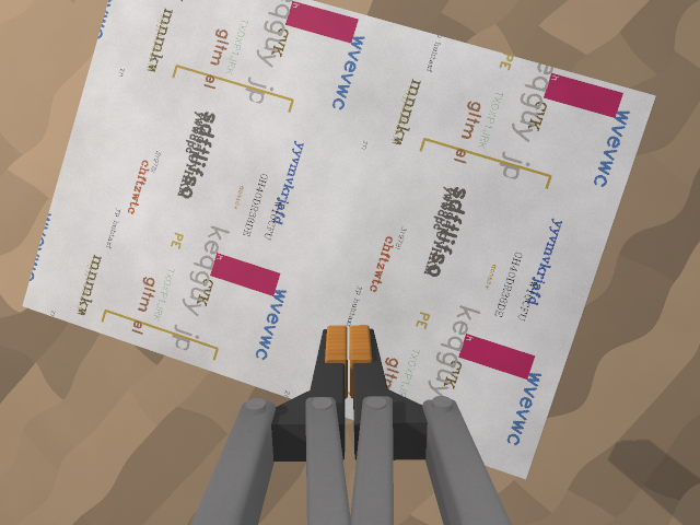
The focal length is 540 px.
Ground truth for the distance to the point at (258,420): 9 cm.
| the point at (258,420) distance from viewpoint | 9 cm |
